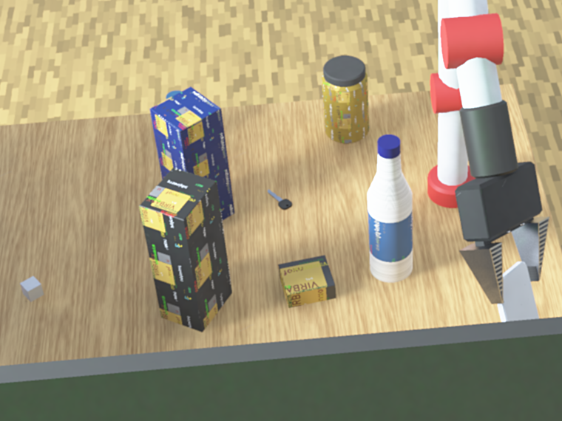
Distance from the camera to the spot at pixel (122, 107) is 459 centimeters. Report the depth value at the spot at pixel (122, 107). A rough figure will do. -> 459 centimeters
